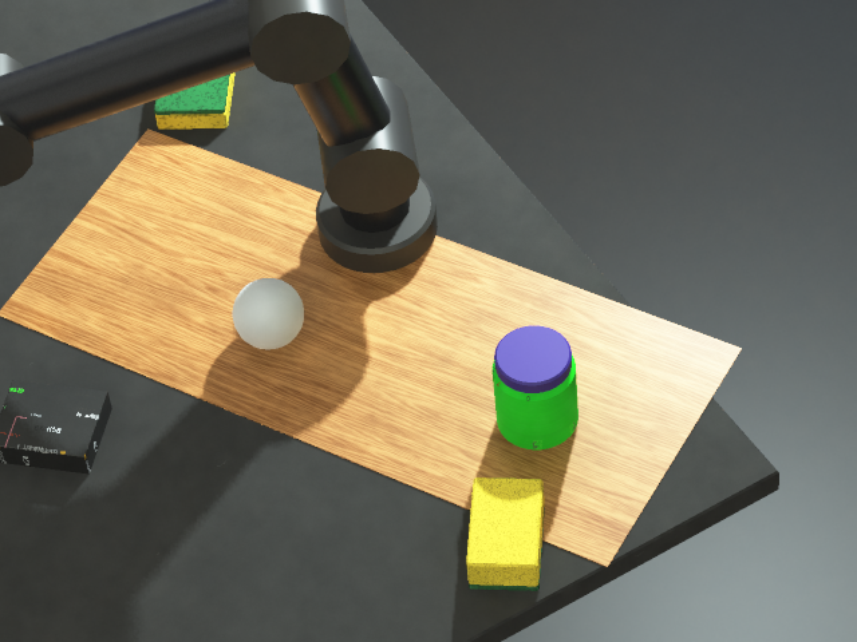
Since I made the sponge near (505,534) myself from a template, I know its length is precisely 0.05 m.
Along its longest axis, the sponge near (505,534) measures 0.05 m.
